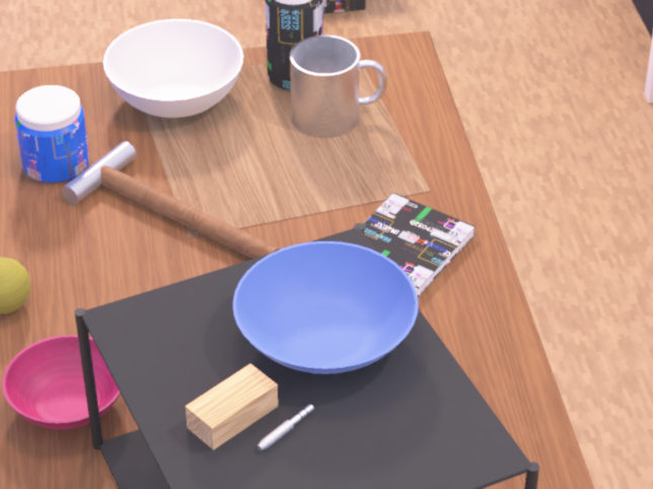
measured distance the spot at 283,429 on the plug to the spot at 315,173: 0.66 m
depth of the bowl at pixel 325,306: 1.72 m
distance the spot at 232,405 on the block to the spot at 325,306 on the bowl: 0.18 m
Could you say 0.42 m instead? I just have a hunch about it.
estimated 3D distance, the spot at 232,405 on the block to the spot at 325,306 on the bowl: 0.18 m
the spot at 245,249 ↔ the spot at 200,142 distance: 0.24 m
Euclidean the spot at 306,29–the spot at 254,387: 0.77 m
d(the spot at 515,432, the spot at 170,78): 0.76 m
